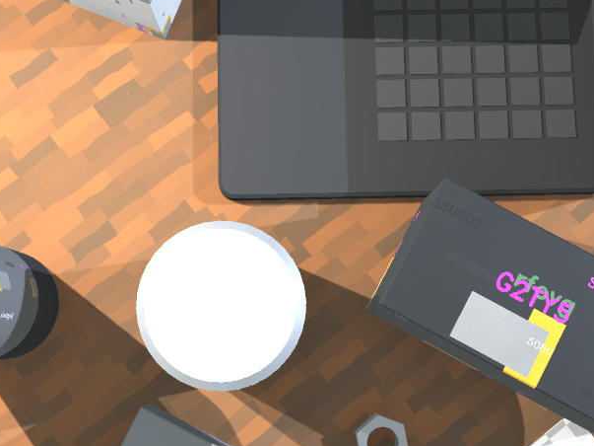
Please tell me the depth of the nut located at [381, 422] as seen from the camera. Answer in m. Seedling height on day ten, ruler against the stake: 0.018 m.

0.461

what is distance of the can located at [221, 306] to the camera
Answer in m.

0.372

